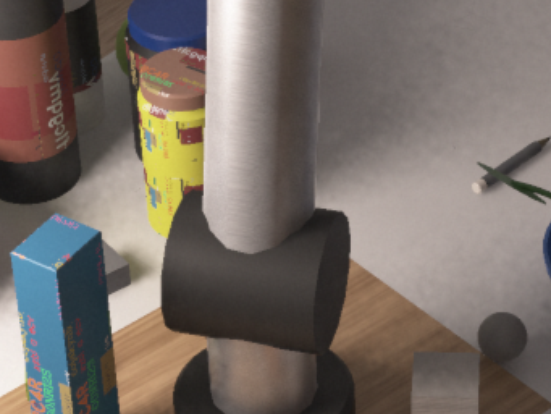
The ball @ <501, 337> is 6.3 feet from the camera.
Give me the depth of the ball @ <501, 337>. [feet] 6.3 feet
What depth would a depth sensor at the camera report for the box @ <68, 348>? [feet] 5.8 feet
